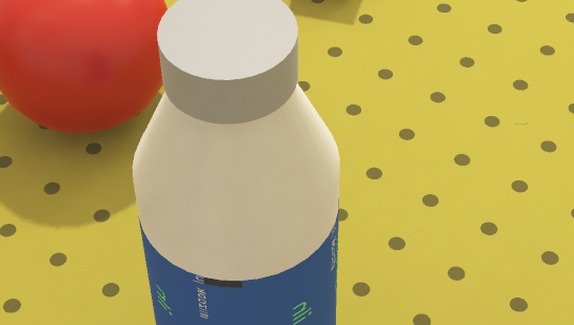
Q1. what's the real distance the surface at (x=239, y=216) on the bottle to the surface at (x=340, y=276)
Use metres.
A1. Around 0.12 meters, point to point.

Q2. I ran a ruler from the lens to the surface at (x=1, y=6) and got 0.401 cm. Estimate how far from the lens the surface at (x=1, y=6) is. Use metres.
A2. That 0.401 cm doesn't fit this picture. I'd estimate 0.401 meters.

